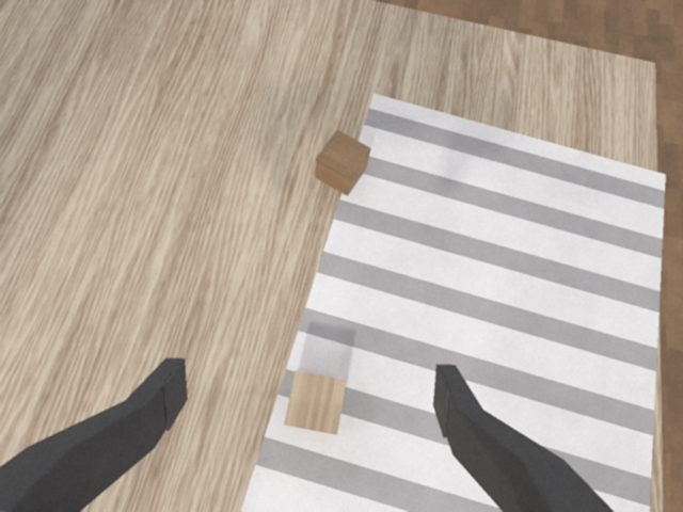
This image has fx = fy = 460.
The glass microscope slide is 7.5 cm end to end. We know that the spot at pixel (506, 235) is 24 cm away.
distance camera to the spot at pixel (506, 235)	24 cm
